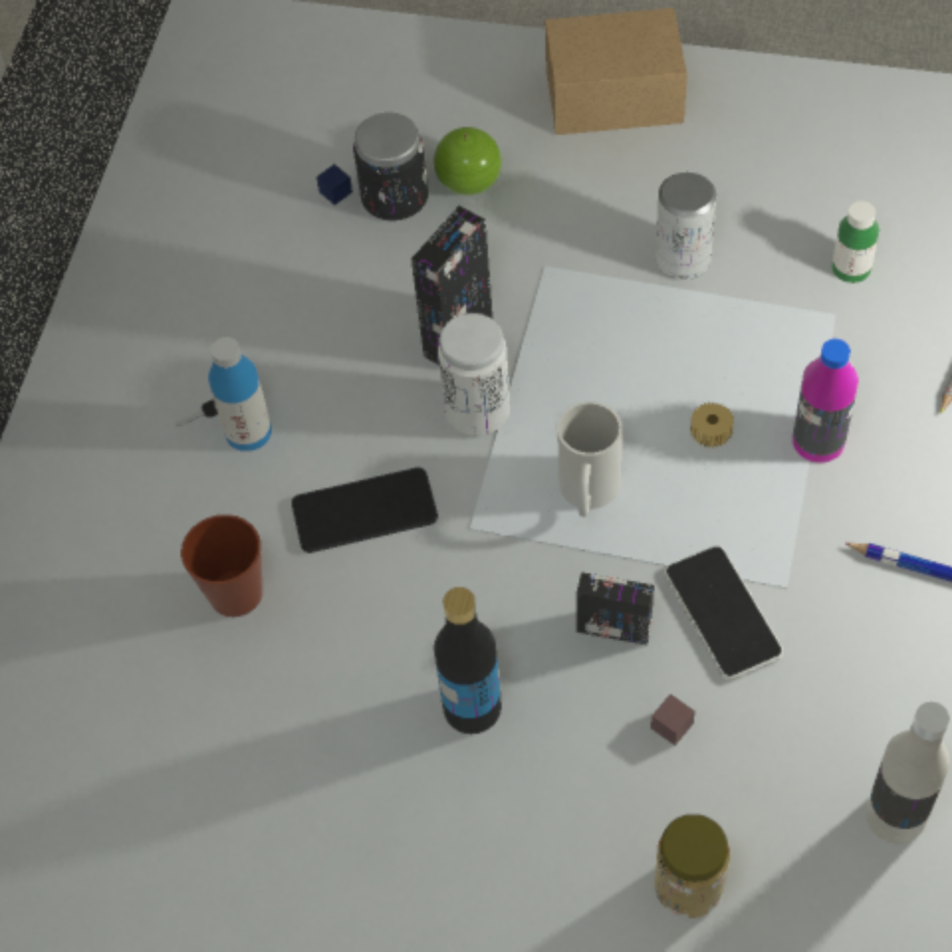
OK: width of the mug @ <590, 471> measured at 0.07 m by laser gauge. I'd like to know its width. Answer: 0.07 m.
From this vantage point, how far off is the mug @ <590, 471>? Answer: Approximately 2.11 m.
